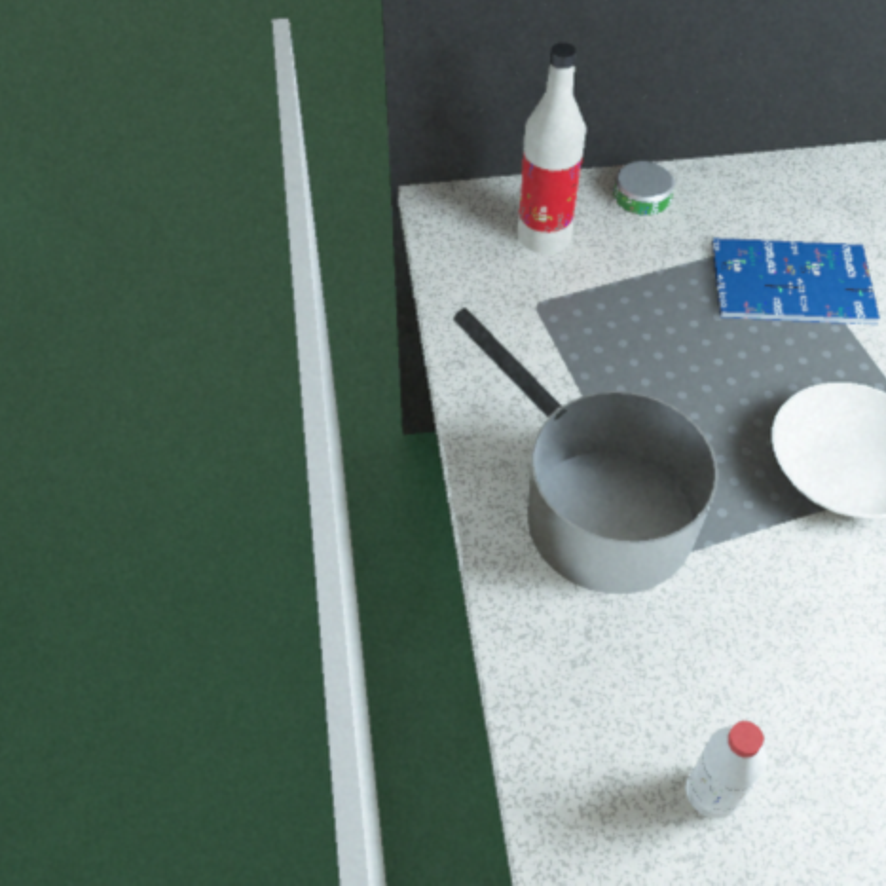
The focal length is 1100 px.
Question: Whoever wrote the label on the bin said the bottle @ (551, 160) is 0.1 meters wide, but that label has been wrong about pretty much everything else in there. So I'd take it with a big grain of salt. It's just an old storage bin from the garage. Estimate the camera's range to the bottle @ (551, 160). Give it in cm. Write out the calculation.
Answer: Actual span ≈ 7.3 cm
Edge pixels: (524, 145), (581, 150)
Apparent span = √((581 - 524)² + (150 - 145)²) = 57 px
Distance = focal length · actual span / apparent span = 1100 · 7.3 / 57 = 140.9 cm
